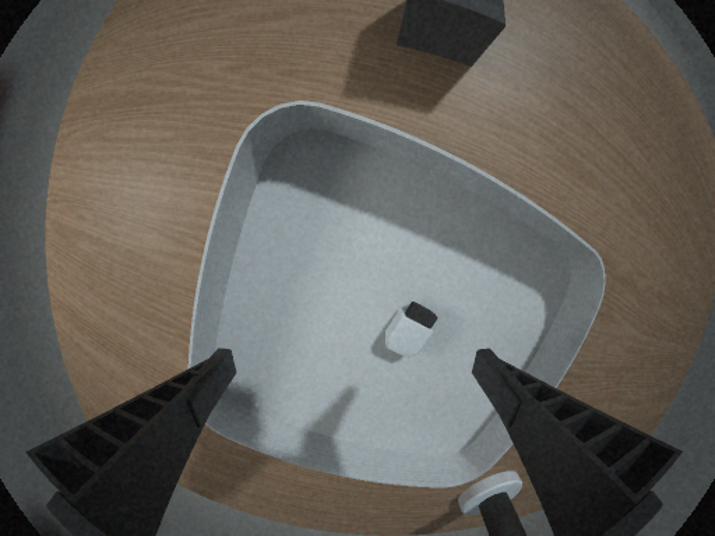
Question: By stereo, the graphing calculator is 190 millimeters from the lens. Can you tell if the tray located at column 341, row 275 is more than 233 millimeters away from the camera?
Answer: no

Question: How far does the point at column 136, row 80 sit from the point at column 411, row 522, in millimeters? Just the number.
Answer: 629

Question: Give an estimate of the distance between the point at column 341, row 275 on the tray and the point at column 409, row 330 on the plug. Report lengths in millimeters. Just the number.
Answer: 55

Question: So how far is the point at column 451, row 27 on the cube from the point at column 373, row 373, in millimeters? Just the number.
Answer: 238

